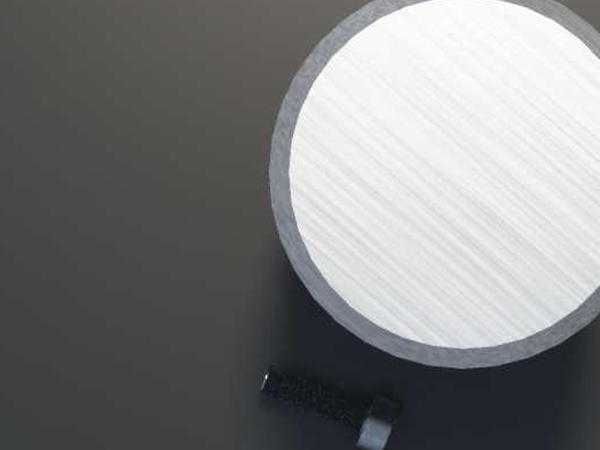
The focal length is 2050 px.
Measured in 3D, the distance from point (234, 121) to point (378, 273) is 12 cm.
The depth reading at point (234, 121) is 50 cm.
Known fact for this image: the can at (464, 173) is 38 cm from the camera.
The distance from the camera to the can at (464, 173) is 38 cm.
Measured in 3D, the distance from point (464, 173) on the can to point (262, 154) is 12 cm.
